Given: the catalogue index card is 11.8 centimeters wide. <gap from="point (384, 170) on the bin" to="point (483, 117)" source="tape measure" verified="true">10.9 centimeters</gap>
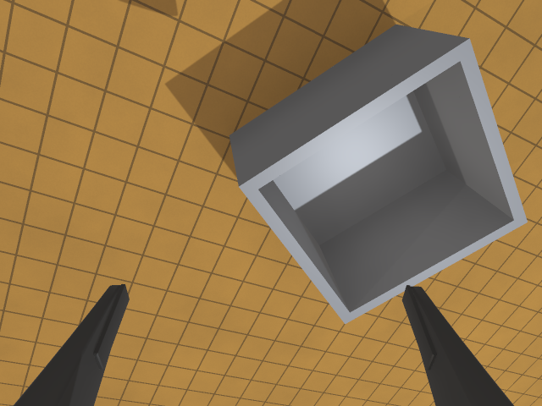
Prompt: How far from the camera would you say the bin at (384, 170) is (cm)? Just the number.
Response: 32.7

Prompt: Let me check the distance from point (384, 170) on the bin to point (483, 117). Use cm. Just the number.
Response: 10.9

